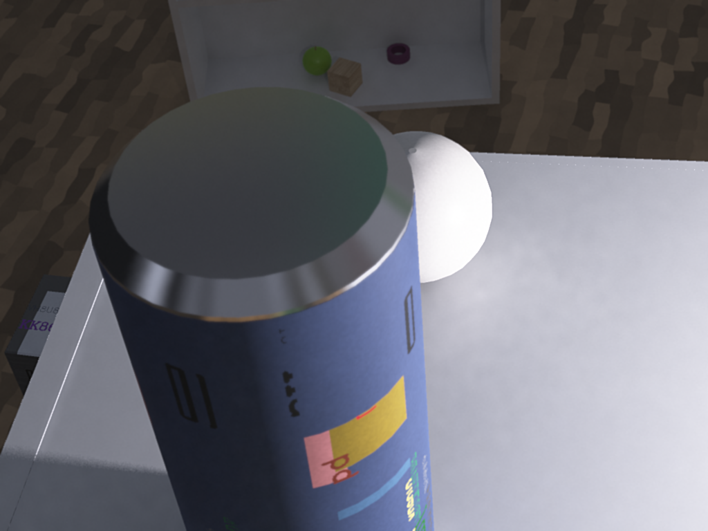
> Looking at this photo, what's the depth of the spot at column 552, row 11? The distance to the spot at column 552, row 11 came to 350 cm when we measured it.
350 cm
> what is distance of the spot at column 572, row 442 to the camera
41.2 cm
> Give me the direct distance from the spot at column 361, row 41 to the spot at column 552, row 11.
55.7 cm
